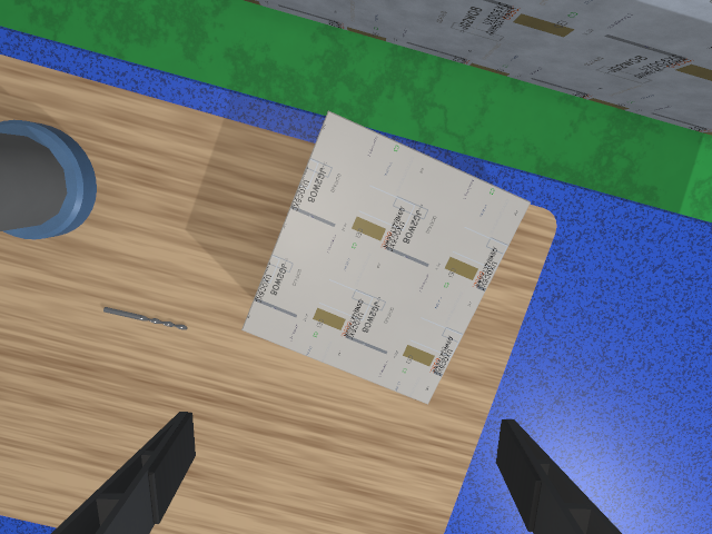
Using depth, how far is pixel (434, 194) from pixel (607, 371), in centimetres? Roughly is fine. 24 cm.
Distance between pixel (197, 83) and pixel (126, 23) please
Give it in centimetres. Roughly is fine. 99 cm.
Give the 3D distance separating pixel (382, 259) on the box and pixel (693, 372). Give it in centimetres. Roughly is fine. 31 cm.
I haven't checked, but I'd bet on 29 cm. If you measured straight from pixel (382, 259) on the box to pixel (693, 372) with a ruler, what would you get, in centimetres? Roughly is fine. 31 cm.
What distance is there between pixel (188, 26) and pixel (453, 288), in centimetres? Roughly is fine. 111 cm.
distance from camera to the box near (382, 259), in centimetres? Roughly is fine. 29 cm.
